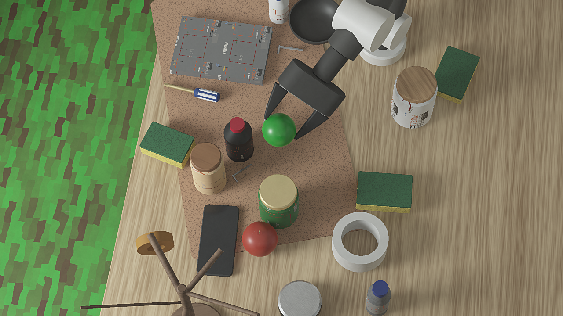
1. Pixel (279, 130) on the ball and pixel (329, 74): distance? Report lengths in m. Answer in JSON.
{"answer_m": 0.14}
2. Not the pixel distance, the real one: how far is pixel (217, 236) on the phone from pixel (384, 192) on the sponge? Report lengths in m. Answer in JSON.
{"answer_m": 0.35}
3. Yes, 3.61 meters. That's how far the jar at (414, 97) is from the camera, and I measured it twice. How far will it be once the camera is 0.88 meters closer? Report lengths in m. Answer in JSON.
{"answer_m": 2.73}
